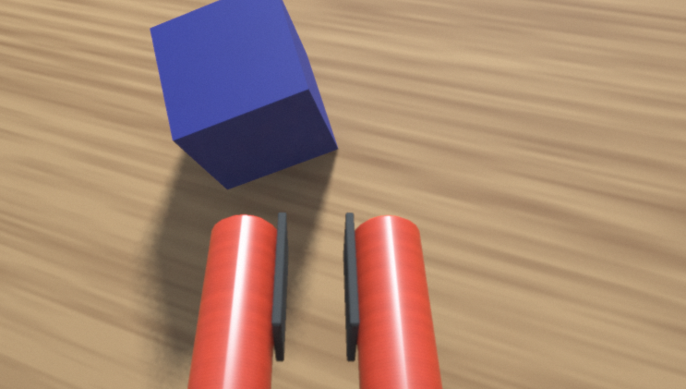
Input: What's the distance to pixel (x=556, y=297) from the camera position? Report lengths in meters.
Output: 0.15 metres
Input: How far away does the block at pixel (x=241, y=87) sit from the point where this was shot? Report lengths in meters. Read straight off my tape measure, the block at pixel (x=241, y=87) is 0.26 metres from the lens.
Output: 0.26 metres
